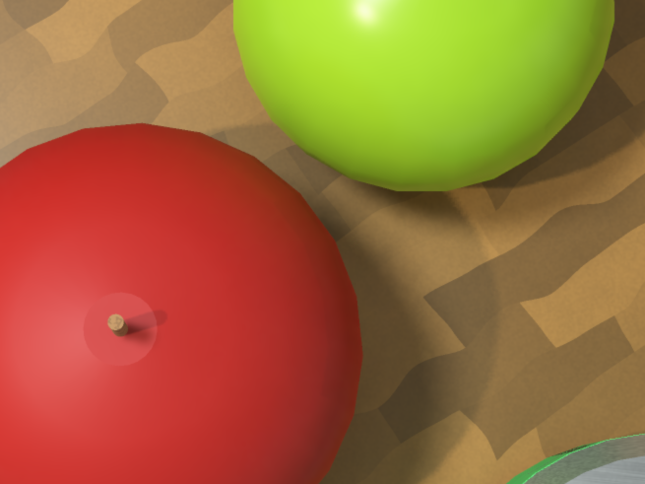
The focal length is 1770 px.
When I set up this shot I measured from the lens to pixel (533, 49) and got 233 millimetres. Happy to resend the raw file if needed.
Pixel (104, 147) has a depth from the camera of 227 millimetres.
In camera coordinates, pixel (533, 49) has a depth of 233 millimetres.
